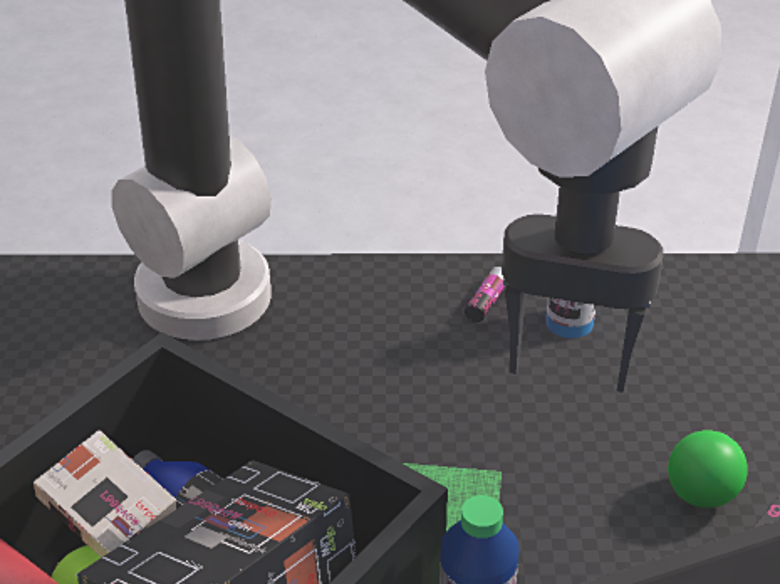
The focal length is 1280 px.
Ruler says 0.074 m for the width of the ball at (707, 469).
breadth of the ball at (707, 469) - 0.074 m.
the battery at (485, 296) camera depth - 1.5 m.
